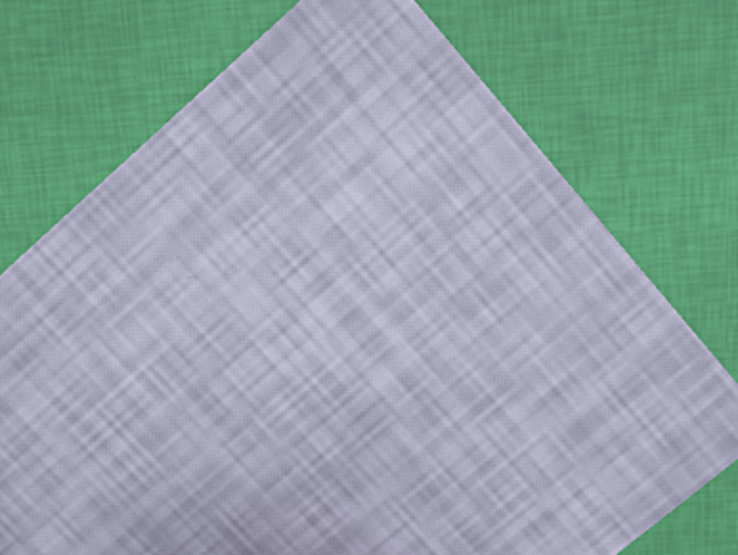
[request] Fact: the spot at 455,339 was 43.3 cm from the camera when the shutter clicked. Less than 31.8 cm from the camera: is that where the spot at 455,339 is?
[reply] nope
